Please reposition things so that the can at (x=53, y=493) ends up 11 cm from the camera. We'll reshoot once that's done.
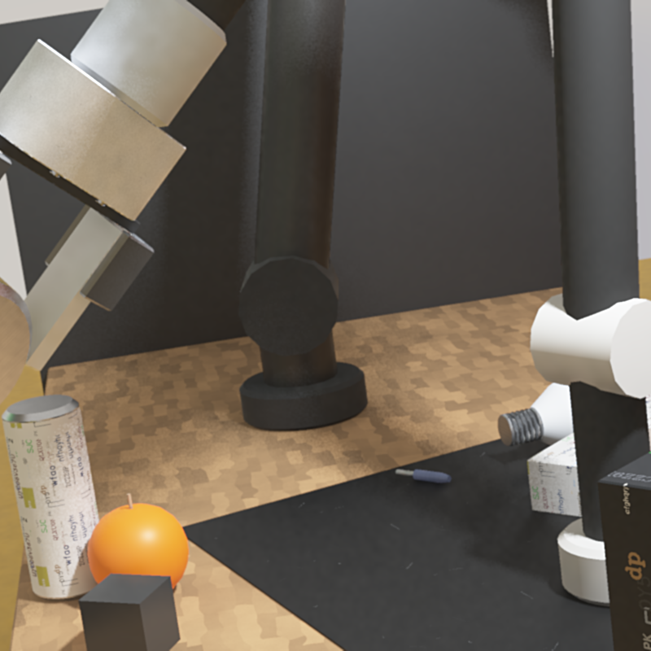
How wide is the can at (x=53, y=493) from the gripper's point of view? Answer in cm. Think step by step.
Distance from the camera ≈ 103.8 cm
Edges: (18, 504), (93, 492)
Size in the image = √((93 - 18)² + (504 - 492)²) = 76 px
Focal length ≈ 1540 px
Physical size = distance from the camera × size in the image / focal length = 103.8 × 76 / 1540 = 5.1 cm
